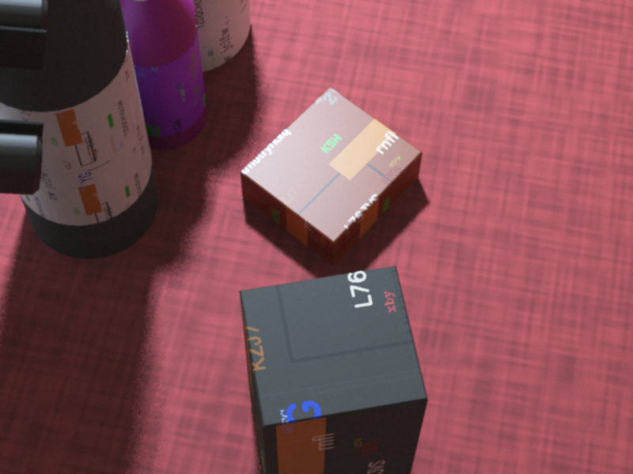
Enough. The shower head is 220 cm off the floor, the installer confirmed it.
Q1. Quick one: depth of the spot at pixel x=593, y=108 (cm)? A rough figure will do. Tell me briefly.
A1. Approximately 78 cm.

